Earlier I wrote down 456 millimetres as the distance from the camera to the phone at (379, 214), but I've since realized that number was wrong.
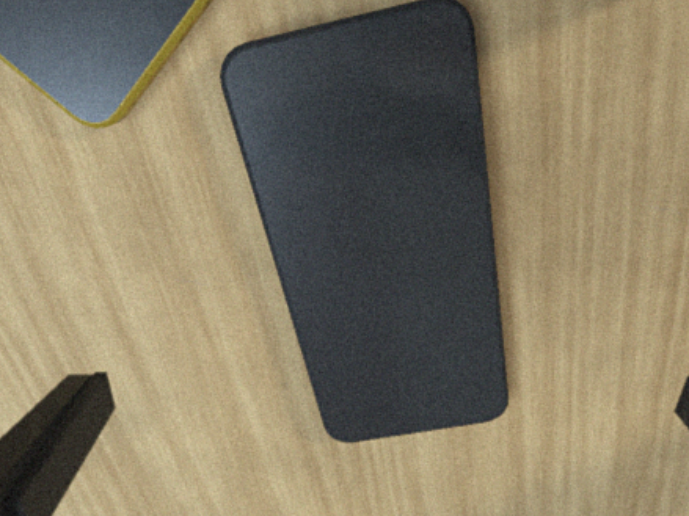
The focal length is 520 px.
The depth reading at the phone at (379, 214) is 161 millimetres.
